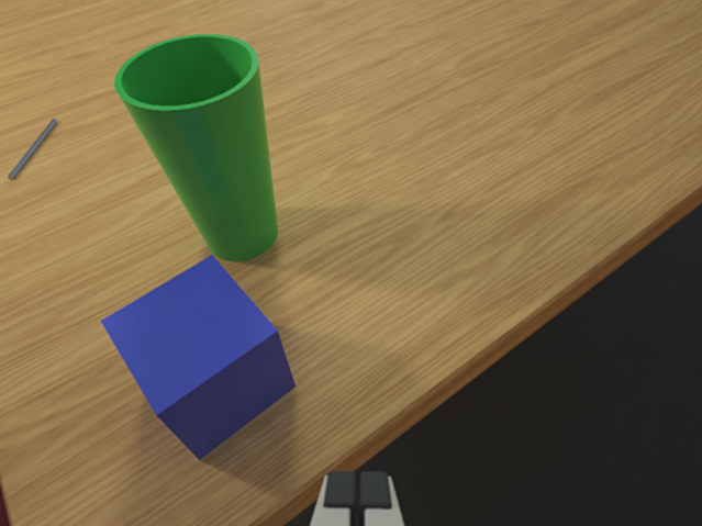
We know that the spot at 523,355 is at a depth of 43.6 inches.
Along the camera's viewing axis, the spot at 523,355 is 43.6 inches out.
